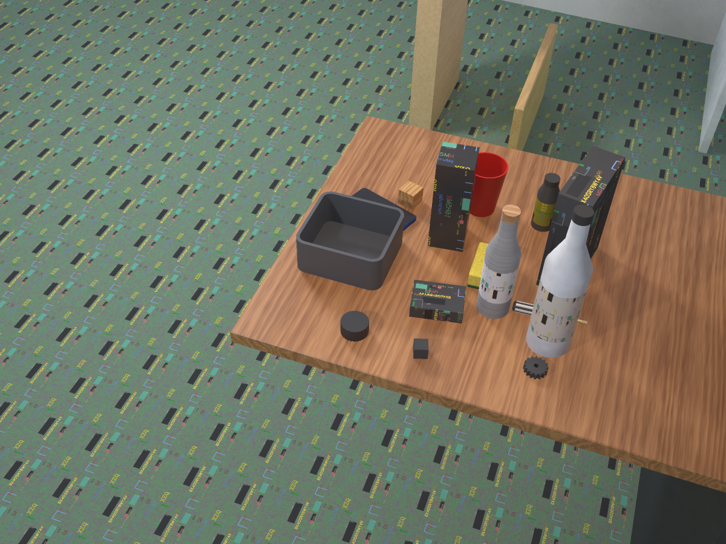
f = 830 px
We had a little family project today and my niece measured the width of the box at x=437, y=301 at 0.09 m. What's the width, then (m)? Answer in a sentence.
The span of the box at x=437, y=301 from edge to edge is 0.09 m.

